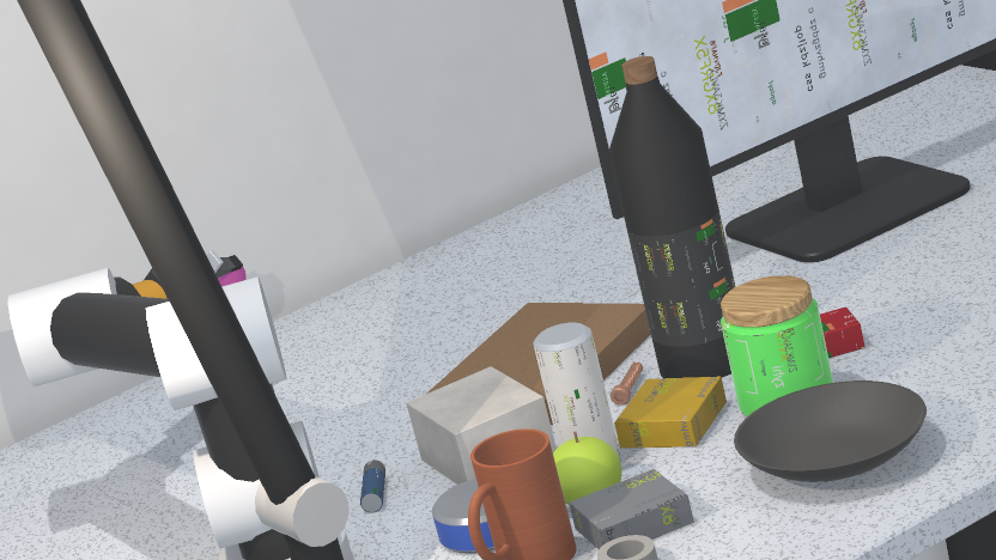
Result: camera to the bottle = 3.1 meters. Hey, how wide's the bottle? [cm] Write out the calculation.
Distance from the camera = 310.0 cm (your figure)
Endpoints: (626, 229), (718, 208)
Size in pixels = sqrt((718 - 626)^2 + (229 - 208)^2) = 94 px
Focal length: about 2630 px
Physical size = distance from the camera * size in pixels / focal length = 310.0 * 94 / 2630 = 11.1 cm
